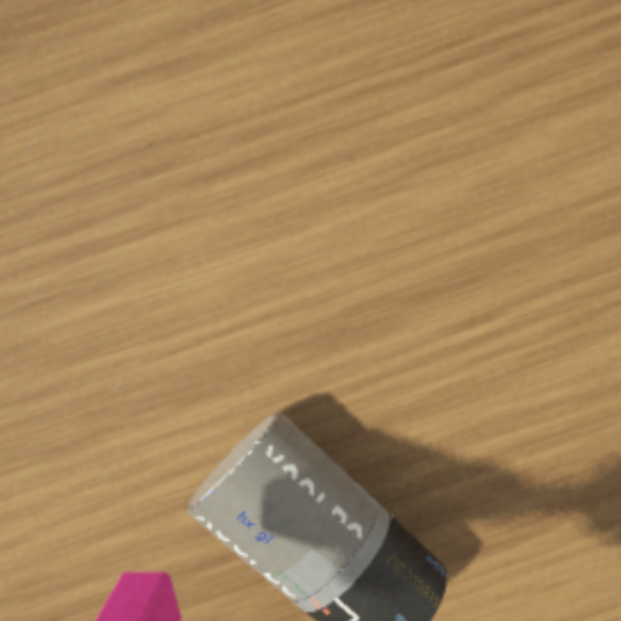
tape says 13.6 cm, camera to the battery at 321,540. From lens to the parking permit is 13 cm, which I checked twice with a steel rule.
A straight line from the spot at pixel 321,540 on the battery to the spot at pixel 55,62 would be 12.5 cm long.
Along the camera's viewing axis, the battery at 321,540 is 13.6 cm out.
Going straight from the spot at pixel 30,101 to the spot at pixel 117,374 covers 6.5 cm.
